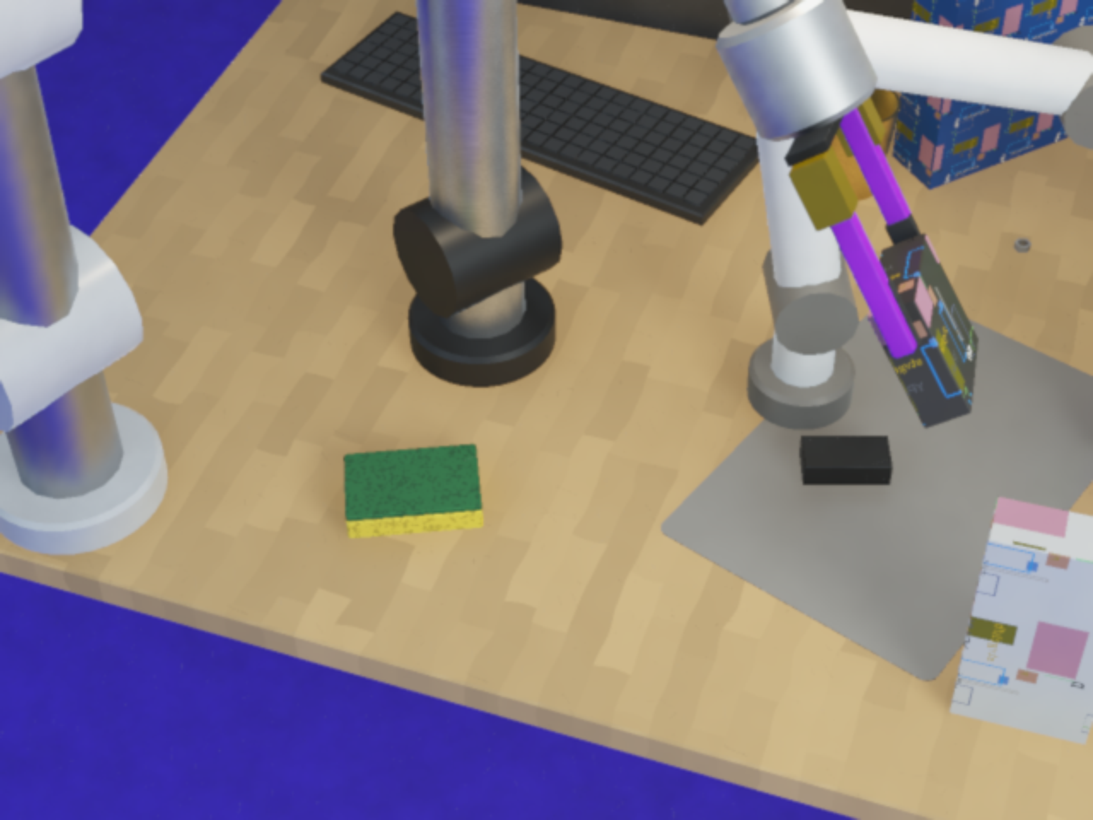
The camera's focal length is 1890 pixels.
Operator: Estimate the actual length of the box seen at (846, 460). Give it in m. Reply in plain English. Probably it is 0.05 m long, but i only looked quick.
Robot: Looks like 0.07 m.
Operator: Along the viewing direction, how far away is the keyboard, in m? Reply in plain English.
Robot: Looks like 1.8 m.
